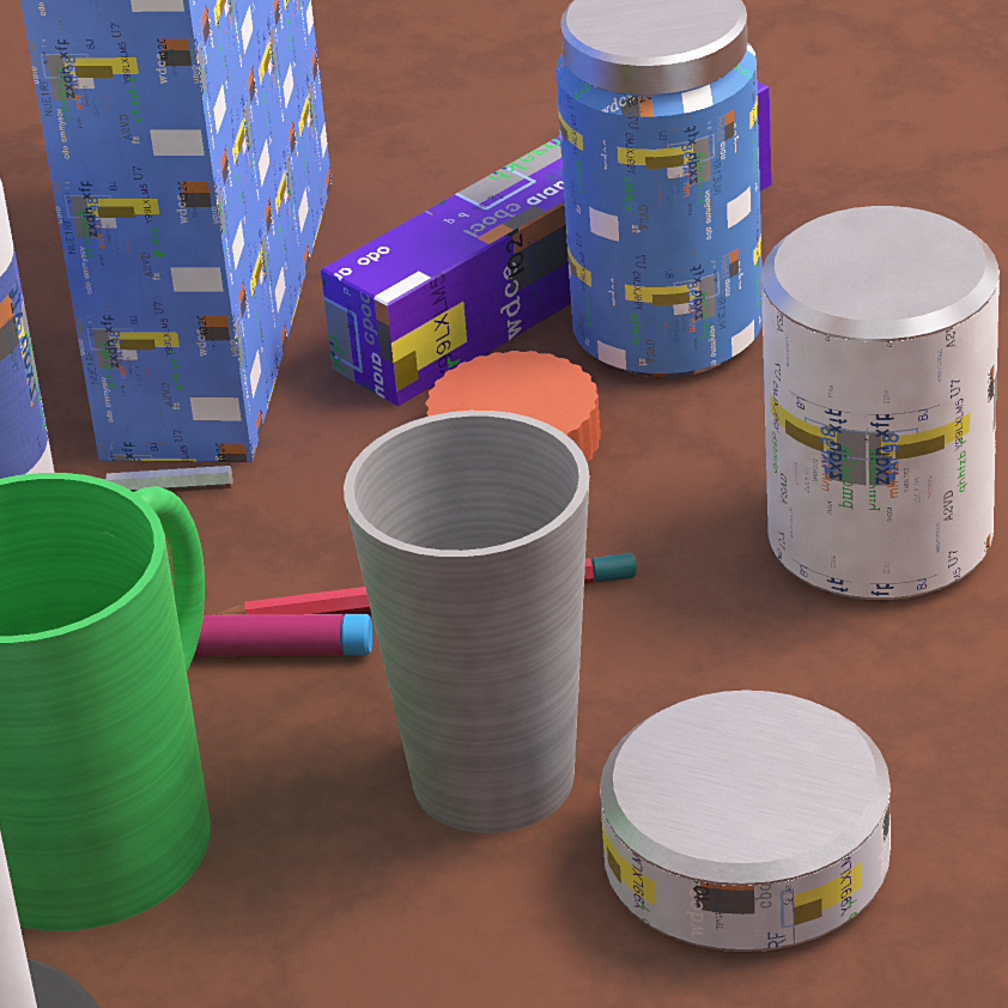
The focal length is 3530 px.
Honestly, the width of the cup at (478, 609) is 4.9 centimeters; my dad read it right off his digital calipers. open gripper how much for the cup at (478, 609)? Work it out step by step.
Physical span: about 4.9 cm (from the question)
No estimate is needed, so the answer is 4.9 cm.
